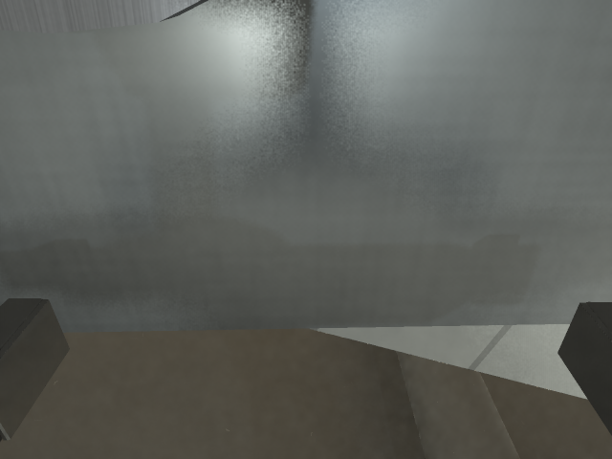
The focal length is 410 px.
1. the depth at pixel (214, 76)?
Pixel (214, 76) has a depth from the camera of 92mm.
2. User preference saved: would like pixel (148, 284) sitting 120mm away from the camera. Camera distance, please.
The scene depth at pixel (148, 284) is 122mm.
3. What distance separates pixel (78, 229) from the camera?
The distance from the camera to pixel (78, 229) is 112mm.
